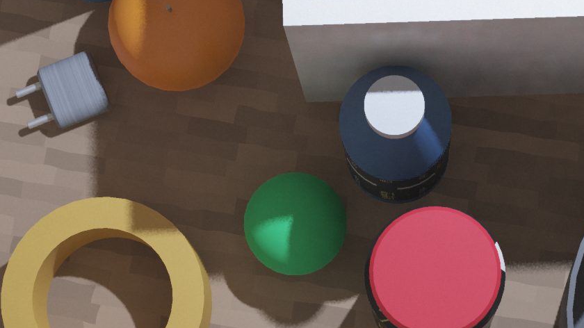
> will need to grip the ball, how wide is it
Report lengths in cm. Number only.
5.6
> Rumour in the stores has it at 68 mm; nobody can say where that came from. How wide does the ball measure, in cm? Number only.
5.6
